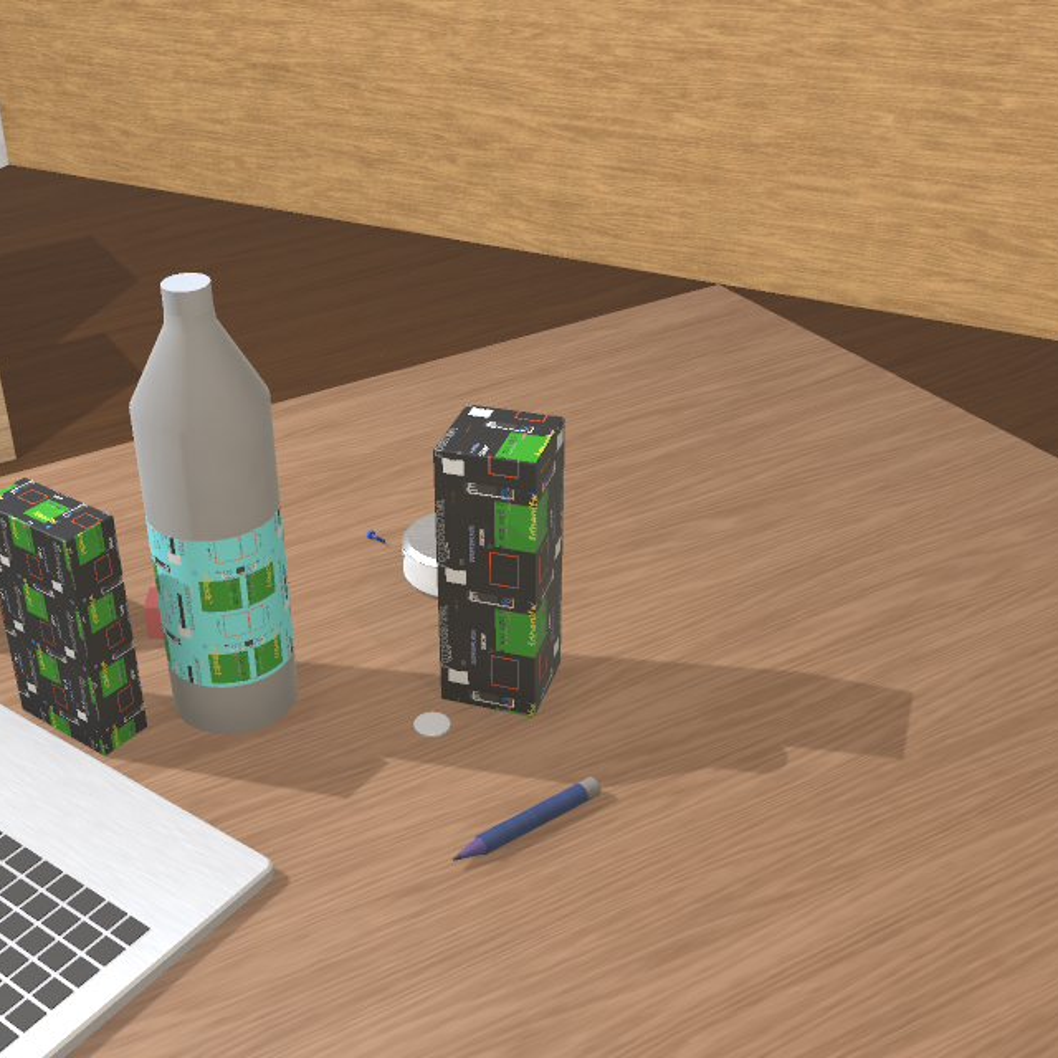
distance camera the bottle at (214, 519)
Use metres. ~0.941 metres
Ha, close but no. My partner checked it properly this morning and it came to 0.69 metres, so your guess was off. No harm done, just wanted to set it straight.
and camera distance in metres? 0.69 metres
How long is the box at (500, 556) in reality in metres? ~0.153 metres
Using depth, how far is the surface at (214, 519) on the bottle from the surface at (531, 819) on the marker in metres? ~0.198 metres
